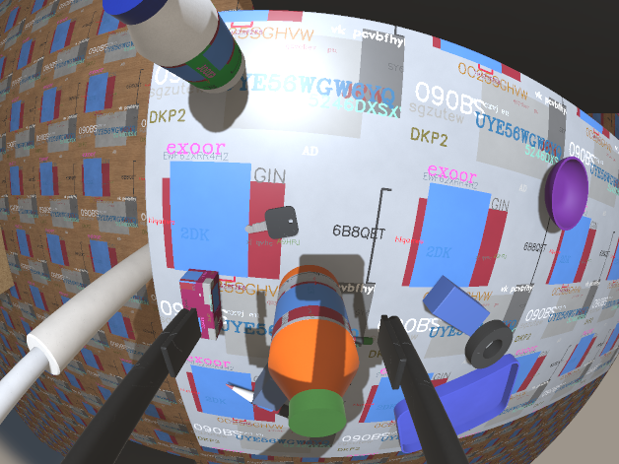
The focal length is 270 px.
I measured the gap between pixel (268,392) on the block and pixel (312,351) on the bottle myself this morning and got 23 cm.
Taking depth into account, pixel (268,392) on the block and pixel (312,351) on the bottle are 23 cm apart.
